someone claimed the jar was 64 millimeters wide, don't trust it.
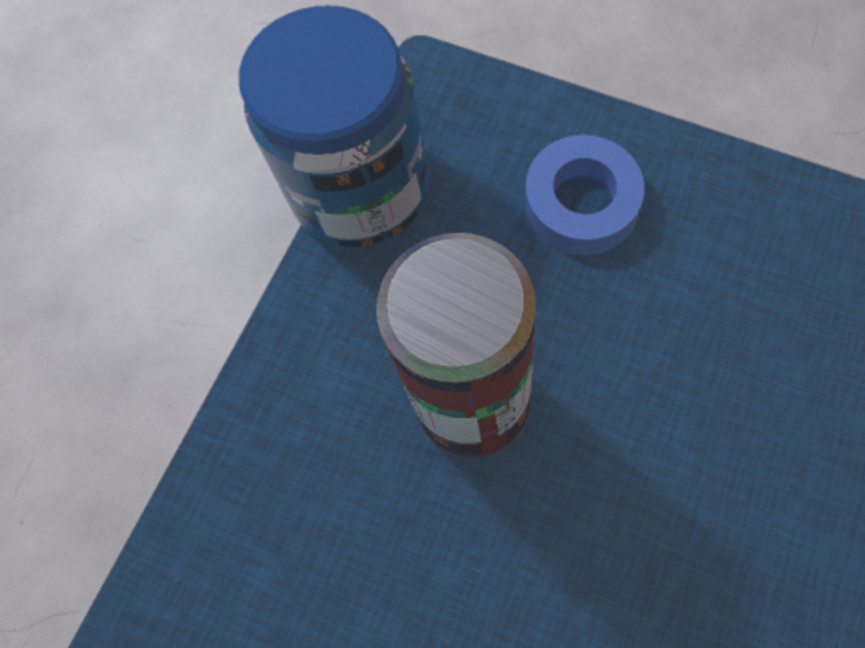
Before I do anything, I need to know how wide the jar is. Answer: 69 millimeters
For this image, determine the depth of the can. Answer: 279 millimeters
